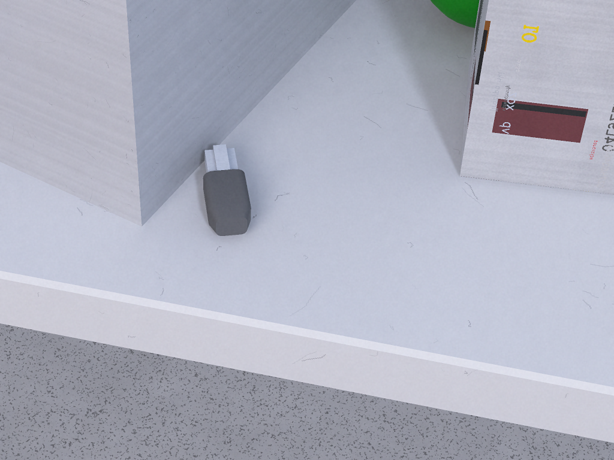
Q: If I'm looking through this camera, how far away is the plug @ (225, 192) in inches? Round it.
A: Around 20 inches
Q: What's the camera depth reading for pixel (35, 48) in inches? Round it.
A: Around 19 inches
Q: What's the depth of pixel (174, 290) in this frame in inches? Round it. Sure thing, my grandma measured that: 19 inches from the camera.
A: 19 inches
